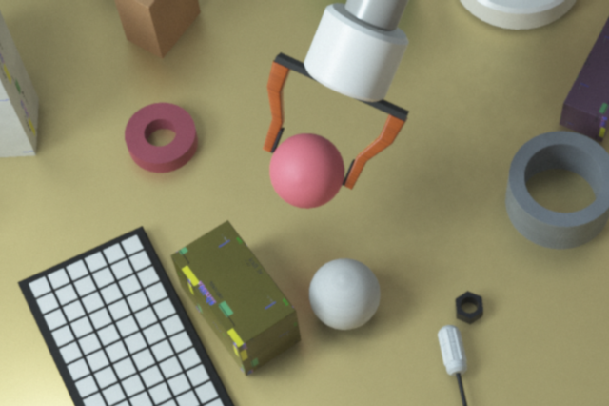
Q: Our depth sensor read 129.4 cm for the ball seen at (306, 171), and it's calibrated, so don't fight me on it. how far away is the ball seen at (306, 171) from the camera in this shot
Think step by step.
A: Distance from the camera: about 129.4 cm (your figure)
So the depth is 129.4 cm.
